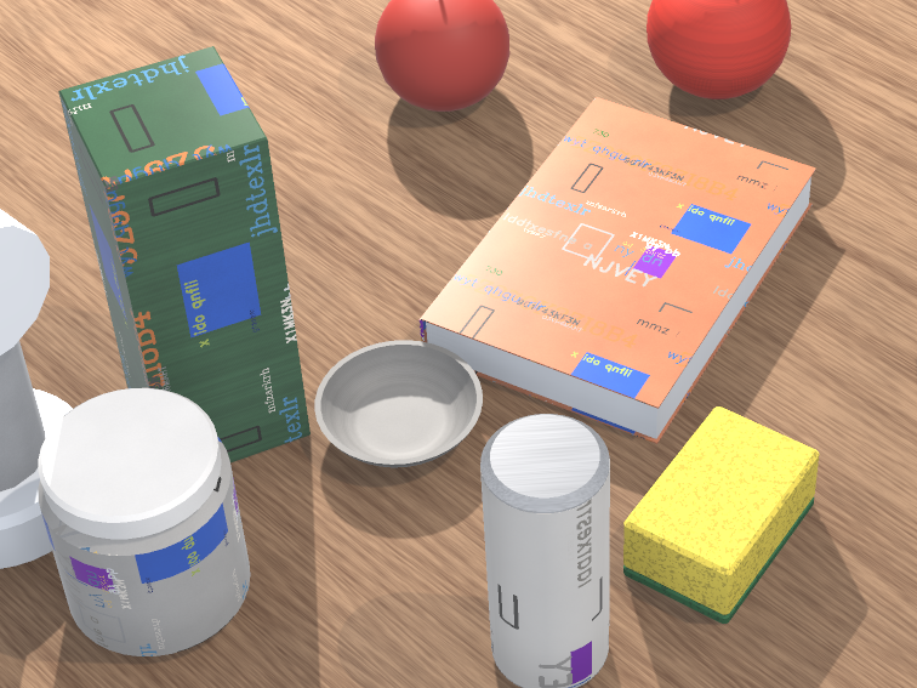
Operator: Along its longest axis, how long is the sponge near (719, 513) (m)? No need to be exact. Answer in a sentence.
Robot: The longest visible dimension of the sponge near (719, 513) is 0.09 meters.
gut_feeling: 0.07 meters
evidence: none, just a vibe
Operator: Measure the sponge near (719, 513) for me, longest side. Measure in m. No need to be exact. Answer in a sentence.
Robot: The span of the sponge near (719, 513) along its longest direction is 0.09 meters.
